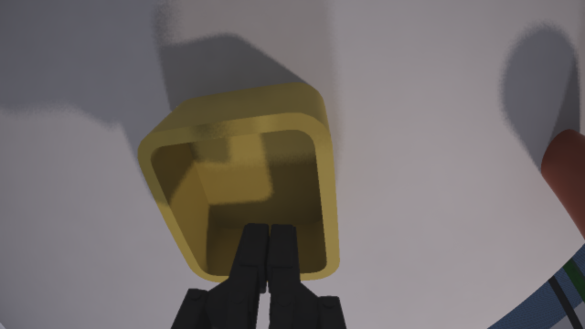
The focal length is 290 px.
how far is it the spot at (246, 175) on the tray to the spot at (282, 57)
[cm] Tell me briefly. About 7.1 centimetres, straight-line.
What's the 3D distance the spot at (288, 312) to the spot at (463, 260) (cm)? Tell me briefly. They're about 19.7 centimetres apart.
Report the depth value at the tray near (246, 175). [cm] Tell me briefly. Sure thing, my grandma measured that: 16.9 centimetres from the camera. It's 16.9 centimetres.
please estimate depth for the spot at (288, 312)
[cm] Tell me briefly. 8.6 centimetres from the camera.
